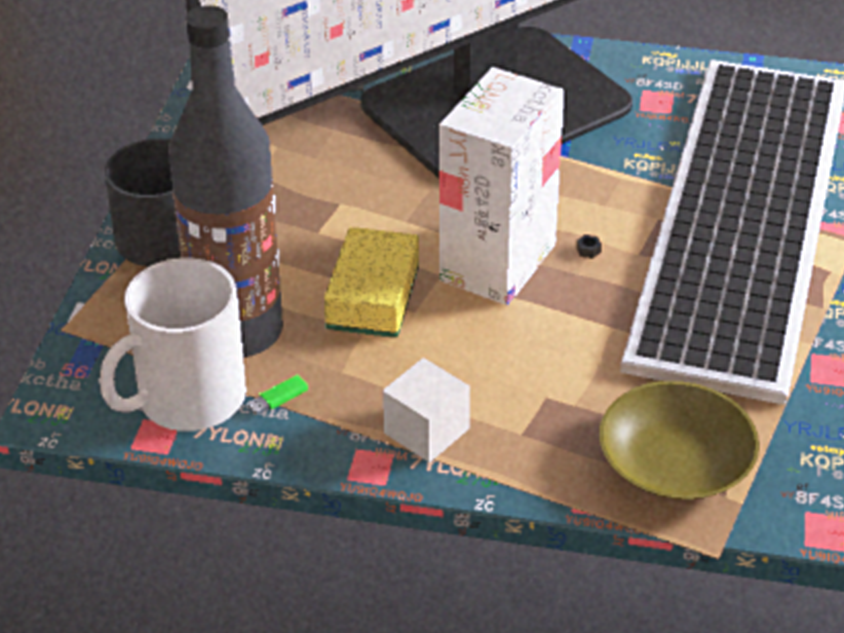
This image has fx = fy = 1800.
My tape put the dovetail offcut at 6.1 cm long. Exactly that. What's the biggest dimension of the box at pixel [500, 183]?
Approximately 19 cm

